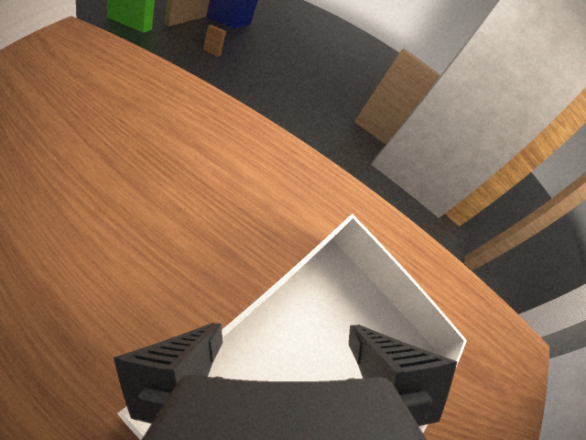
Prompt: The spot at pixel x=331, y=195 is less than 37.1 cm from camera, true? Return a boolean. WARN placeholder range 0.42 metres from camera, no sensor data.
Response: True

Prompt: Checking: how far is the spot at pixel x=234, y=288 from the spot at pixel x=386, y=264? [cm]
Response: 12.4 cm

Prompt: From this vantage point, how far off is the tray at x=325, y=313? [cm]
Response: 20.9 cm

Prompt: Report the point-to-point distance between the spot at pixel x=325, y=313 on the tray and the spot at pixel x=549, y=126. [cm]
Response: 156.5 cm

